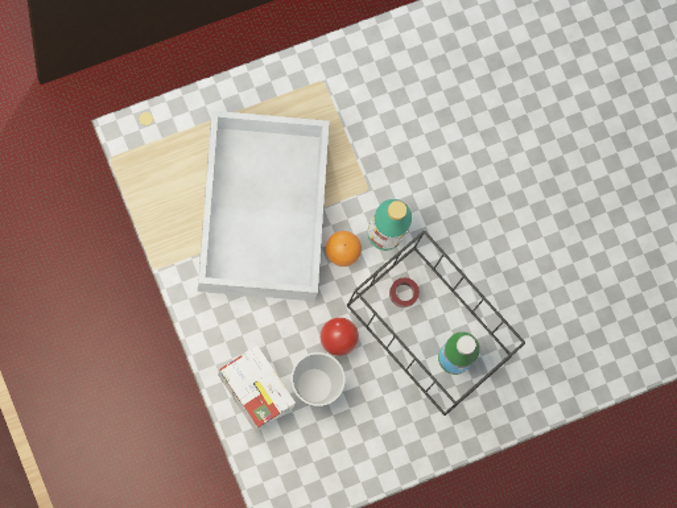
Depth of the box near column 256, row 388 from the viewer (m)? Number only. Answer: 3.62
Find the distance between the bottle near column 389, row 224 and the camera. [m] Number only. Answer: 3.62
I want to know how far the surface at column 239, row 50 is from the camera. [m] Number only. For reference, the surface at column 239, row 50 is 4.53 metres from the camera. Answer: 4.53
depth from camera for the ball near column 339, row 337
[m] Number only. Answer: 3.65
